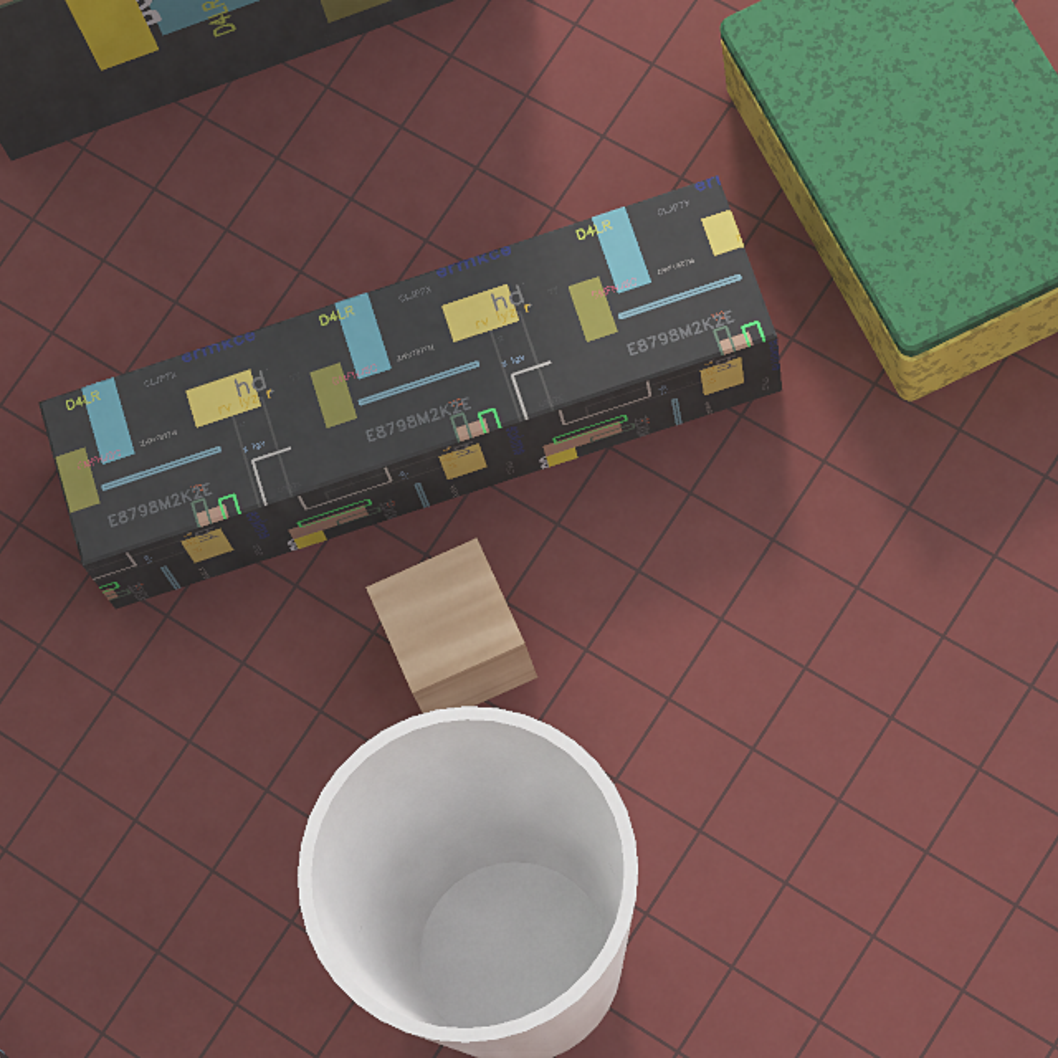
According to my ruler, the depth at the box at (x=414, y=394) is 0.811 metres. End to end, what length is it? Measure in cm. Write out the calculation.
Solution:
Depth ≈ 81.1 cm, as given
Opposite edges: (67, 510), (756, 281)
Span in pixels = √((756 − 67)² + (510 − 281)²) = 726 px
Focal length ≈ 3190 px
Actual span = depth × span in pixels / focal length = 81.1 × 726 / 3190 = 18.5 cm
